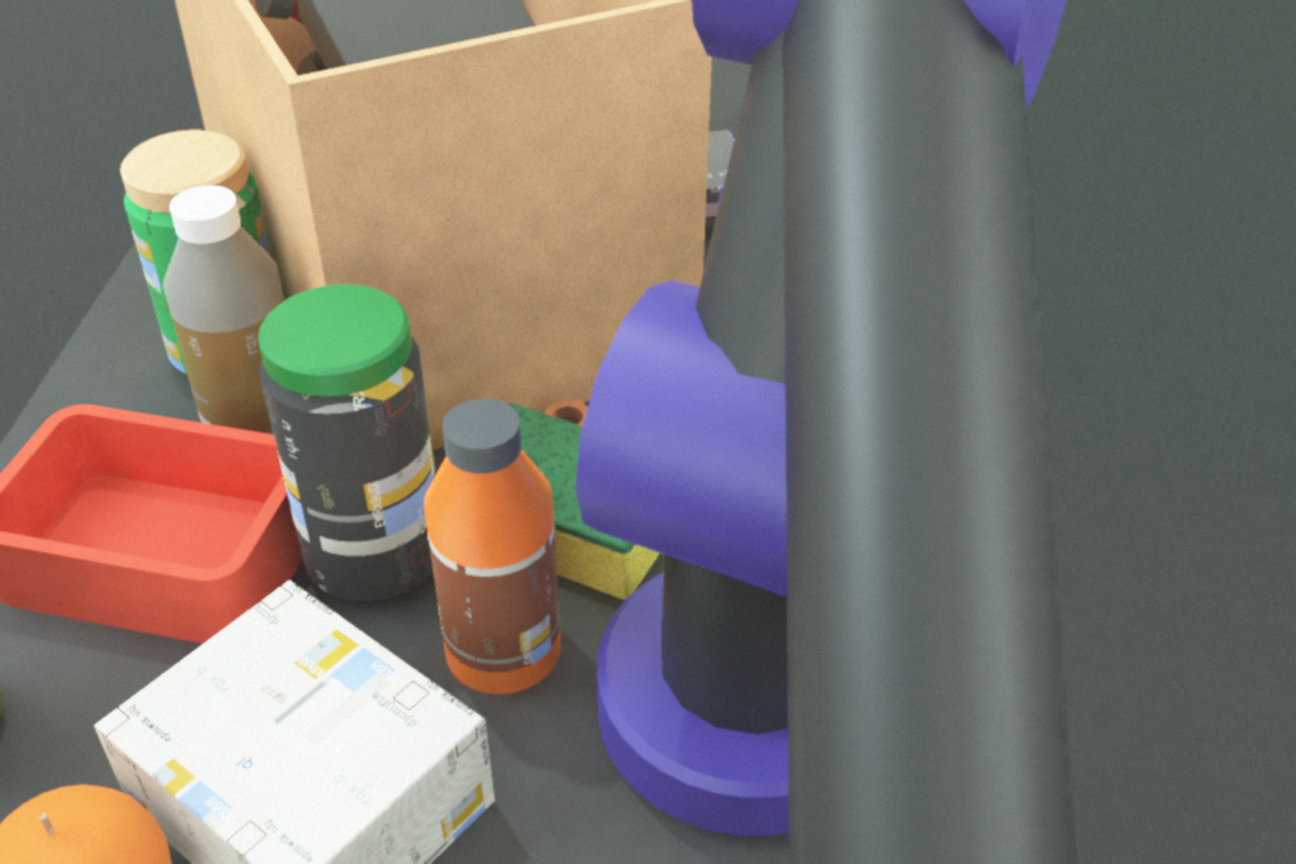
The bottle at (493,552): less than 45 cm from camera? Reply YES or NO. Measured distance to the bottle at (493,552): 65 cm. NO.
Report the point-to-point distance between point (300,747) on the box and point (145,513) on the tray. 26.3 cm.
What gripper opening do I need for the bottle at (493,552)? 5.9 cm.
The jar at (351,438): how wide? 7.8 cm.
